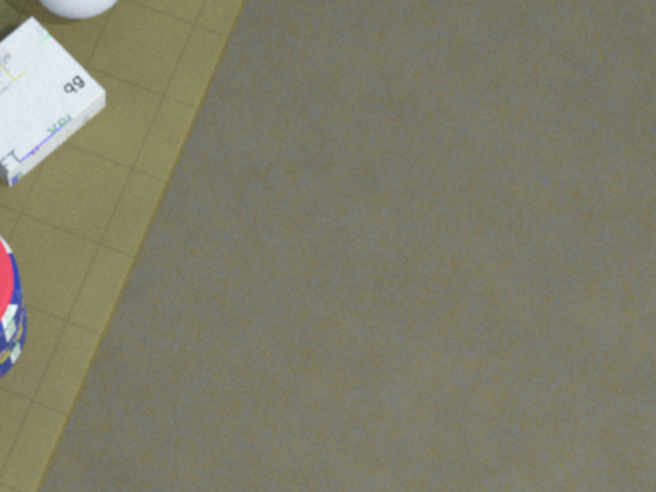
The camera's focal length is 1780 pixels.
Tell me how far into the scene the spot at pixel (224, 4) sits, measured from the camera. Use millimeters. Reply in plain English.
The spot at pixel (224, 4) sits about 1195mm away.

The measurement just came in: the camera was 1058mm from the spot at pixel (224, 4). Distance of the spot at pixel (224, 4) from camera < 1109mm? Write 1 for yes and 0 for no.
1

